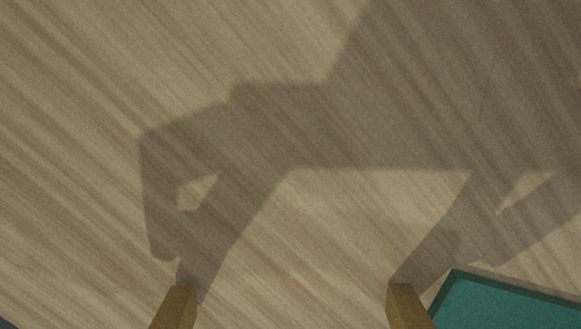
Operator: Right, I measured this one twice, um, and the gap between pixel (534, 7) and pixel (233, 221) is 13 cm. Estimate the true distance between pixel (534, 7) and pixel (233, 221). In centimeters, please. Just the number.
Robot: 13
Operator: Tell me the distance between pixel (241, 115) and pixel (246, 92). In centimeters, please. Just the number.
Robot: 0.9
